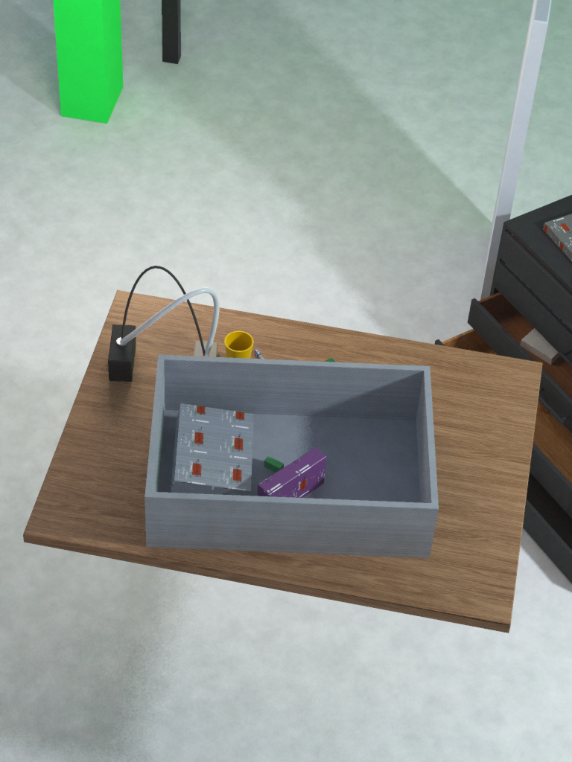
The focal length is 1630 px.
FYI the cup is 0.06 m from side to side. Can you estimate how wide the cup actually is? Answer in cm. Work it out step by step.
Real size ≈ 6.0 cm, as given
So the width is 6.0 cm.
